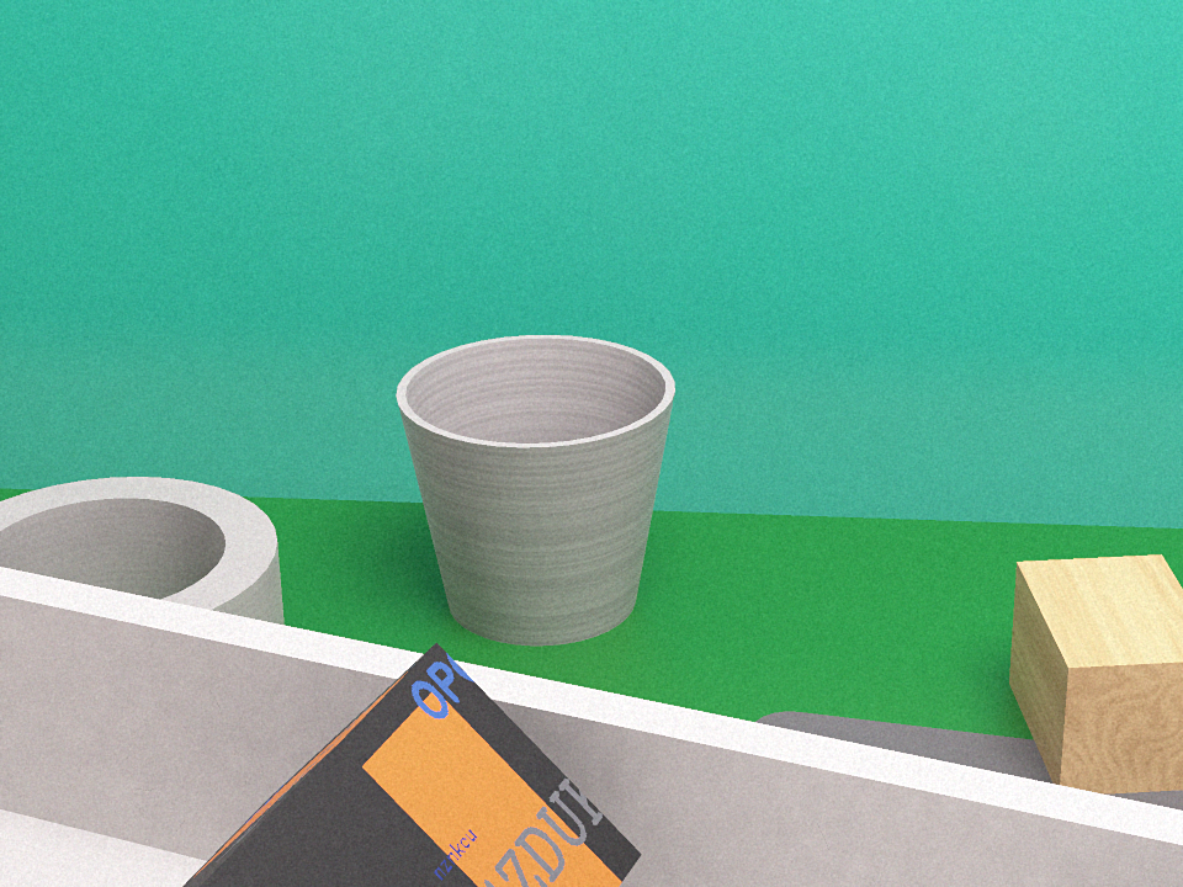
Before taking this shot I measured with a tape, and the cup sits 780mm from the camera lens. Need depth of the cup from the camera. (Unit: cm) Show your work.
Distance from the camera = 78.0 cm (given)
No estimate is needed, so the answer is 78.0 cm.
